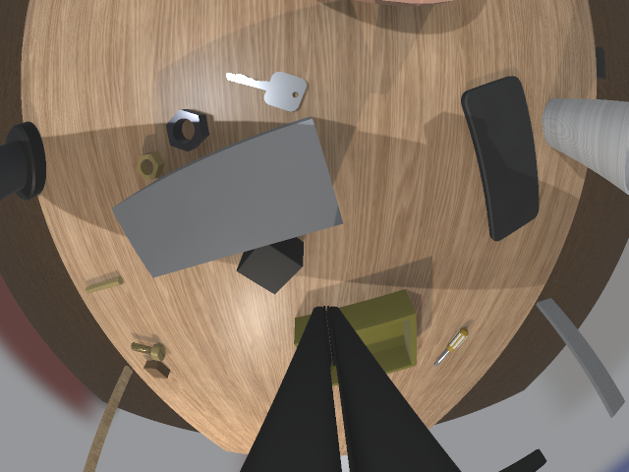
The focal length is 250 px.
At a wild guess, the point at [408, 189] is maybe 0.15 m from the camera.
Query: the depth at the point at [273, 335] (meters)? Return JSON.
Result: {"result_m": 0.25}
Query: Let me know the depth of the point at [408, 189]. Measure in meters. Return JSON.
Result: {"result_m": 0.175}
